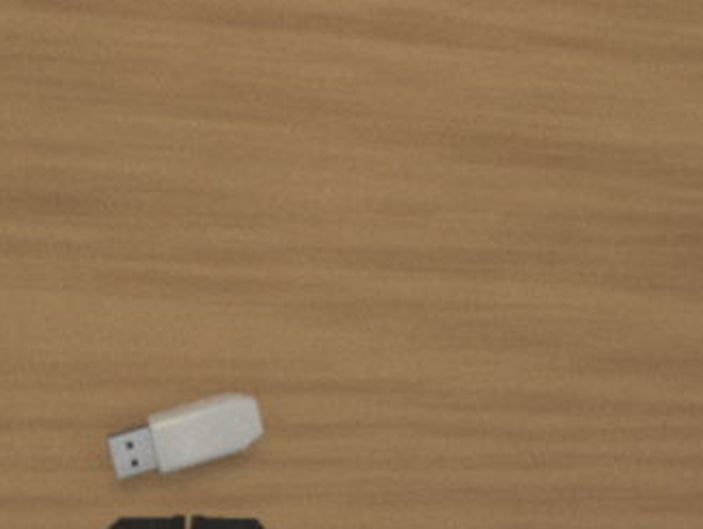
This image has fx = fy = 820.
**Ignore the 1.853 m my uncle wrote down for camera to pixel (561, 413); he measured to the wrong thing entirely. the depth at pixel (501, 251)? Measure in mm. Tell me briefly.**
261 mm.

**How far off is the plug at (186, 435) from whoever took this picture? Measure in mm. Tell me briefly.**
226 mm or so.

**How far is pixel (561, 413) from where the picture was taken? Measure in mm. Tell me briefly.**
It's roughly 273 mm from the lens.

